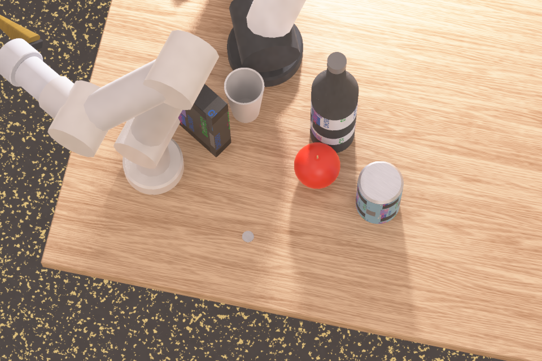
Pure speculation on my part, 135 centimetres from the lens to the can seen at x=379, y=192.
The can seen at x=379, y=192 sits 272 centimetres from the camera.
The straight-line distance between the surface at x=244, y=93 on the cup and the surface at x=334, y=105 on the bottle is 25 centimetres.
